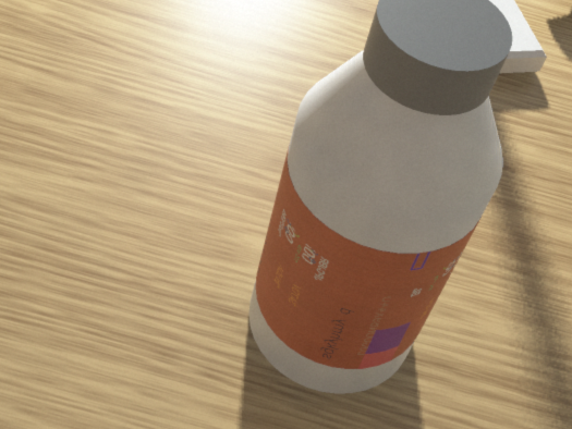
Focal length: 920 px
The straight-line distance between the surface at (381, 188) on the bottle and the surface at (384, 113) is 1.7 centimeters.
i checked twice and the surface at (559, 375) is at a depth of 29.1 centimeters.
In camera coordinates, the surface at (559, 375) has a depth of 29.1 centimeters.
